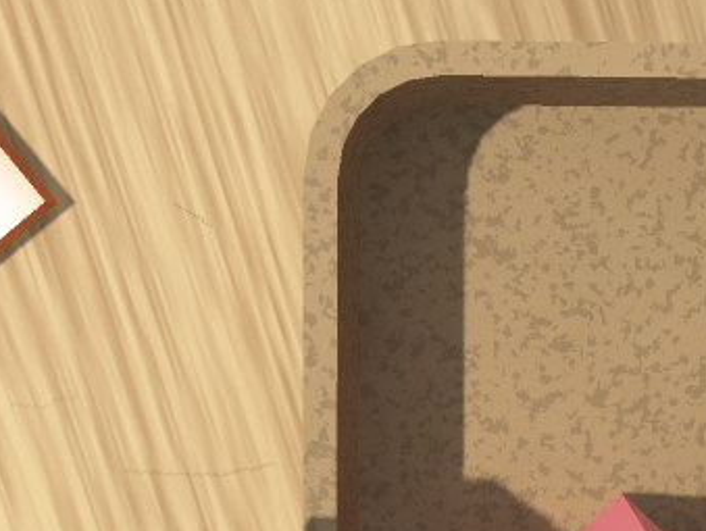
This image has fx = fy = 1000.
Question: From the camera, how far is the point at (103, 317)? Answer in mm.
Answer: 208 mm

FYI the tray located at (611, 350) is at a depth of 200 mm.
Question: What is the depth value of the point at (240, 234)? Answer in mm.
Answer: 212 mm

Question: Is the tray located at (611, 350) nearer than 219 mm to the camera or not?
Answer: Yes

